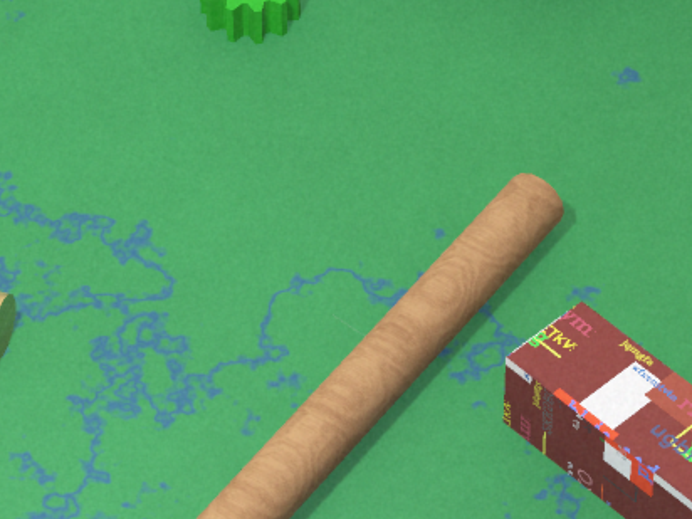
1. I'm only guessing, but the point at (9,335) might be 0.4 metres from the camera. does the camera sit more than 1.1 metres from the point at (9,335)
Yes.
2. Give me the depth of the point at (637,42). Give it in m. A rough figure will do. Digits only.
1.6
